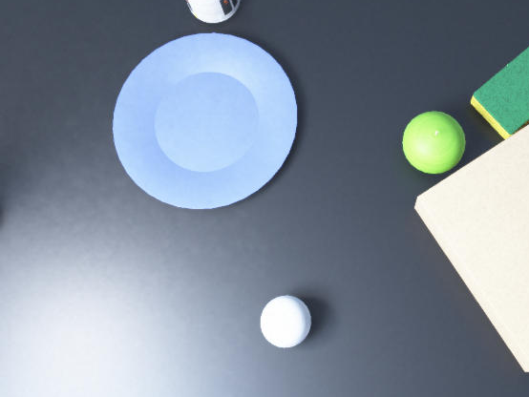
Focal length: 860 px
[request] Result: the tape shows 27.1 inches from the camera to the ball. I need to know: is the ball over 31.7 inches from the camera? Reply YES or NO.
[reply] NO
